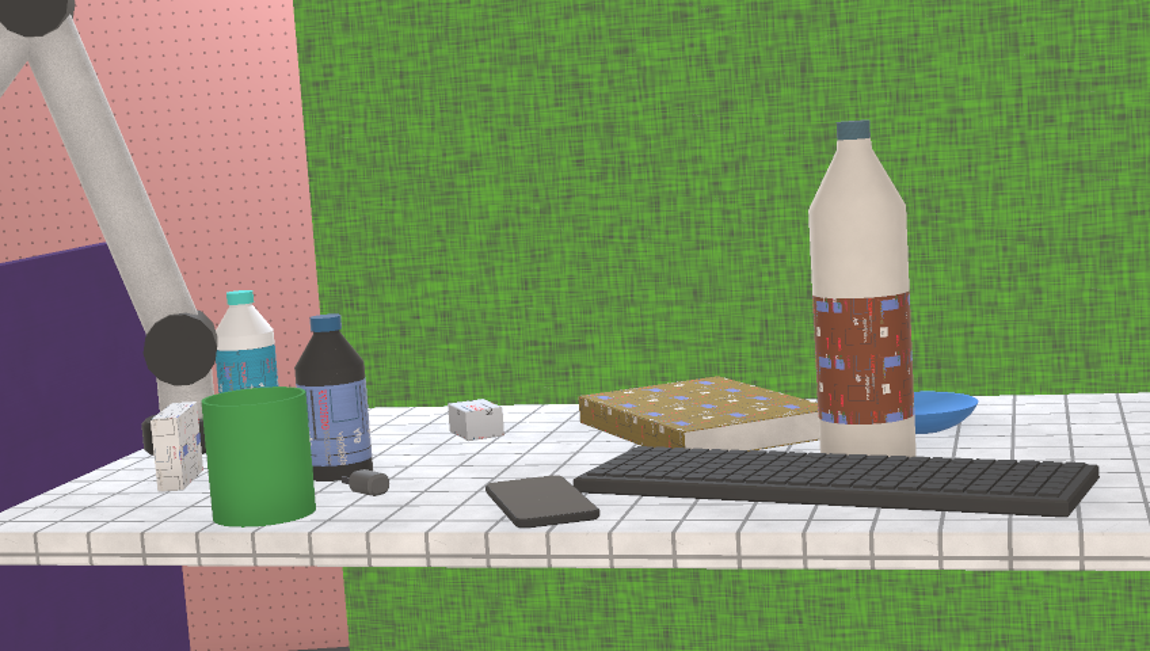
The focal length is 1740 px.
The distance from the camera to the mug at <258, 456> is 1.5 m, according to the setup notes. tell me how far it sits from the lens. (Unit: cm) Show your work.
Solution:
Depth ≈ 150.0 cm (given)
Answer: 150.0 cm
